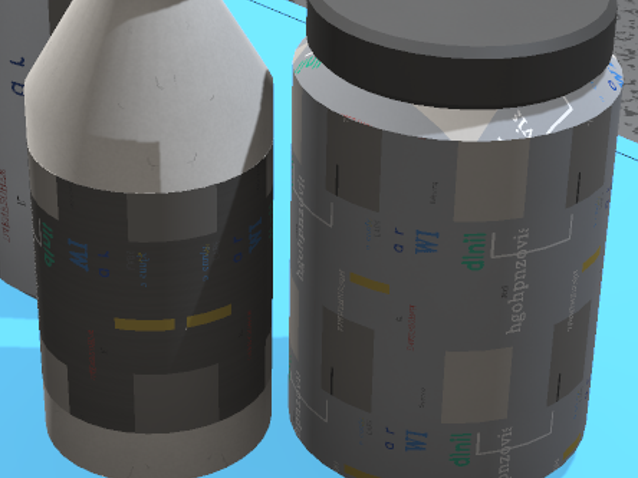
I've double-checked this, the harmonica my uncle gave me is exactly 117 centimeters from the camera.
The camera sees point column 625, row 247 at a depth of 56 centimeters.
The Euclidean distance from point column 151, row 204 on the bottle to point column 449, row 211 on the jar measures 7 centimeters.
